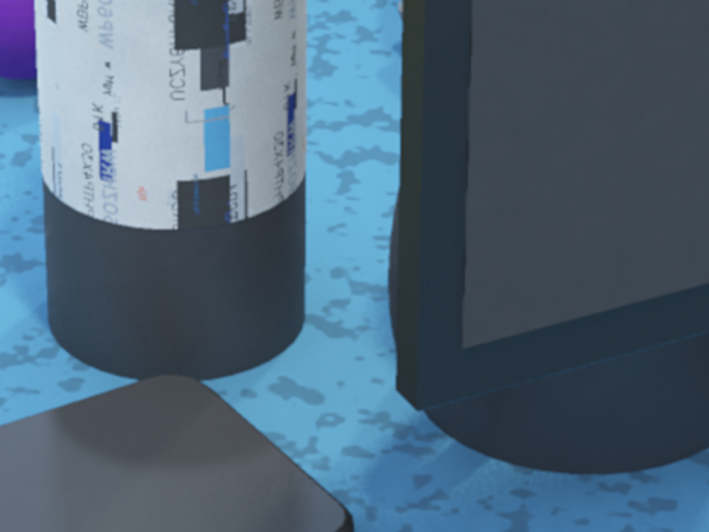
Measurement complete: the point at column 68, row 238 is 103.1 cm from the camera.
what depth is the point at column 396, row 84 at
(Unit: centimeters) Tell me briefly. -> It's 119.6 cm away.
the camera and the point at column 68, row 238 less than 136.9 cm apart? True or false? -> true
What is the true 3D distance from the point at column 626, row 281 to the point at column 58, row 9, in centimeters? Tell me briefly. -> It comes to 22.5 cm.
